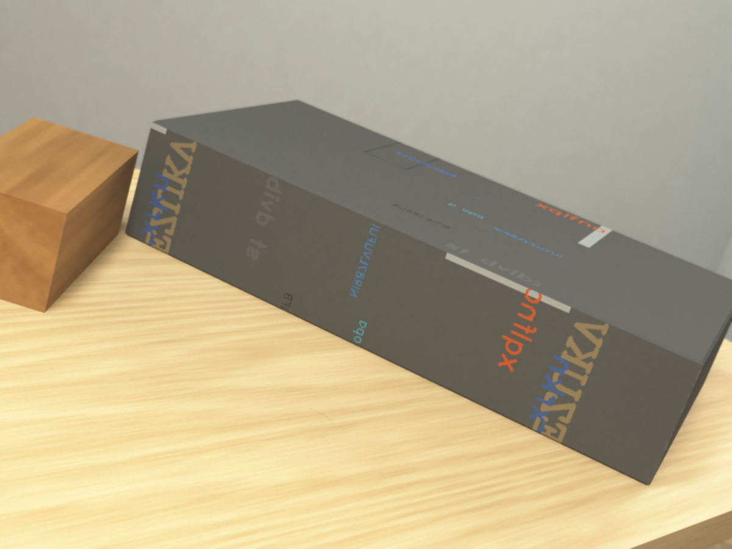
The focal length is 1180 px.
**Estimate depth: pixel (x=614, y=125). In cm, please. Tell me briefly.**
Approximately 434.8 cm.

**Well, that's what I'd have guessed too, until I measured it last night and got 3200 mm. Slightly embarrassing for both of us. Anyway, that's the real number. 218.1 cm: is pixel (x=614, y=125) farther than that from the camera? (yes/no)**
yes

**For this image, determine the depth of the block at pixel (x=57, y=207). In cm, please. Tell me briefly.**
That's 20.1 cm.

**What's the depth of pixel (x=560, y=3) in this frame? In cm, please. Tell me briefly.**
296.6 cm from the camera.

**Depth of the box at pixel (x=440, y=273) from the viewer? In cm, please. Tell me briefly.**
Depth: 22.3 cm.

